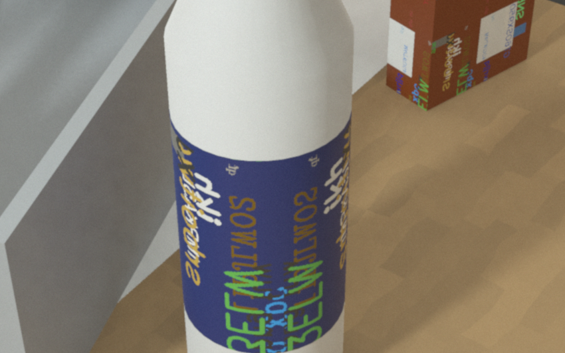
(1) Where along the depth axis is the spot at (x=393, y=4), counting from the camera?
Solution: 76.2 cm
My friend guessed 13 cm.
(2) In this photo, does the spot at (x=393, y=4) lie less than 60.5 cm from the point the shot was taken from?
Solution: no
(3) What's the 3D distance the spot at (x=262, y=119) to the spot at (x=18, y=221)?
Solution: 11.3 cm
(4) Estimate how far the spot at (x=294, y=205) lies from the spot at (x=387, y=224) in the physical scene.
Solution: 18.9 cm
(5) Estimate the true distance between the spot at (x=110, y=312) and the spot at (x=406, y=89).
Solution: 25.1 cm
